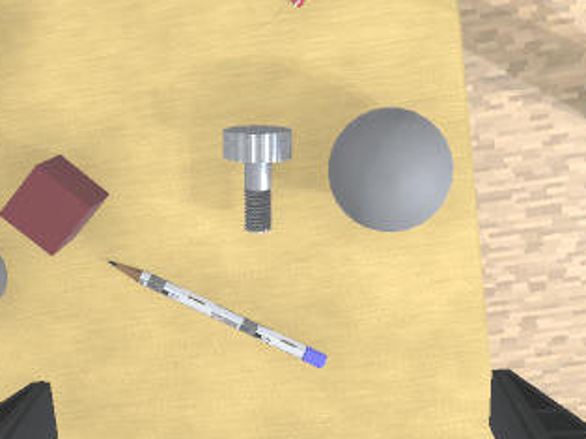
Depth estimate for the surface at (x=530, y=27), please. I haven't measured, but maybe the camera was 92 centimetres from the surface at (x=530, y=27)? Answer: roughly 101.4 centimetres
